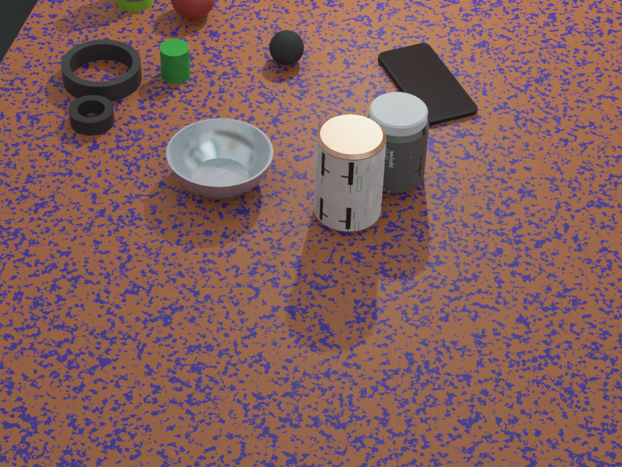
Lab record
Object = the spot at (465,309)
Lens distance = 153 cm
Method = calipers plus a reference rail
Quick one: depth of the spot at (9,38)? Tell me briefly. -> The depth is 340 cm.
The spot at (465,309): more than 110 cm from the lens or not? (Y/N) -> Y.
